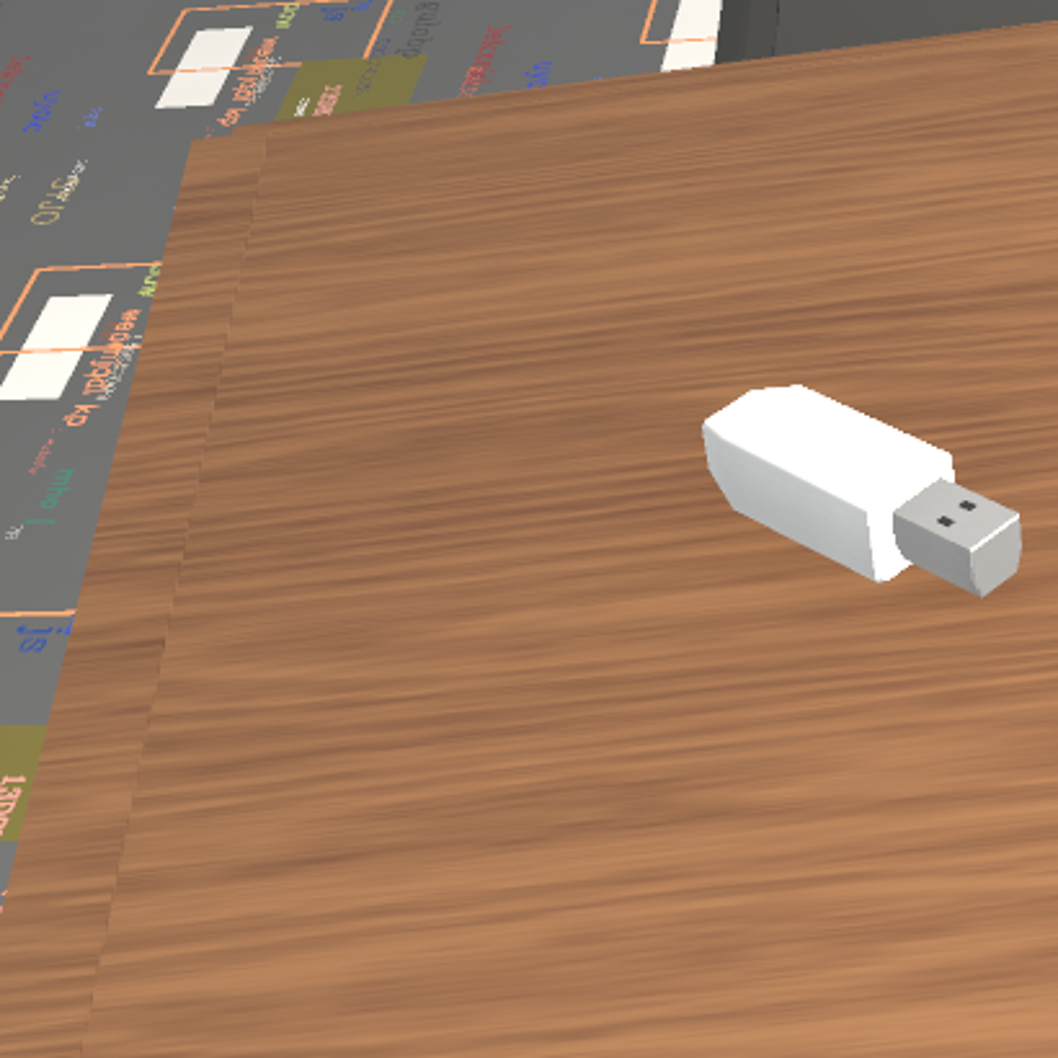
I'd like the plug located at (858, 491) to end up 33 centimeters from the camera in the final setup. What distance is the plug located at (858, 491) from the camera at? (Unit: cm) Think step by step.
True span ≈ 1.6 cm
Opposite edges: (829, 557), (893, 430)
Apparent span = √((893 - 829)² + (557 - 430)²) = 142 px
Focal length ≈ 2900 px
Distance = focal length · true span / apparent span = 2900 · 1.6 / 142 = 32.7 cm
